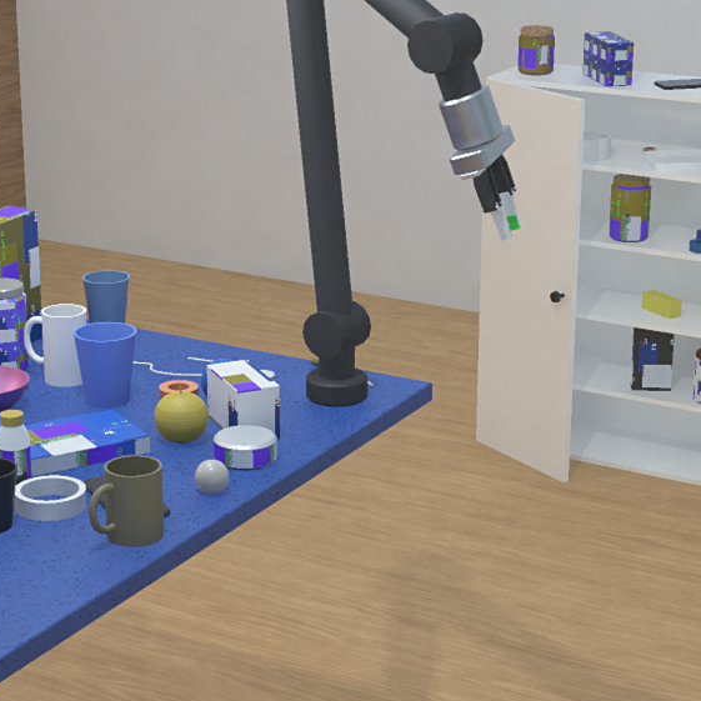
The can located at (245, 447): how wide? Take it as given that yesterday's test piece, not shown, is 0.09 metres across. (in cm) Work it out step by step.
Depth ≈ 263.0 cm
Edges: (214, 447), (276, 447)
Size in pixels = 276 − 214 = 62 px
Focal length ≈ 1980 px
True size = depth × size in pixels ÷ focal length = 263.0 × 62 ÷ 1980 = 8.2 cm
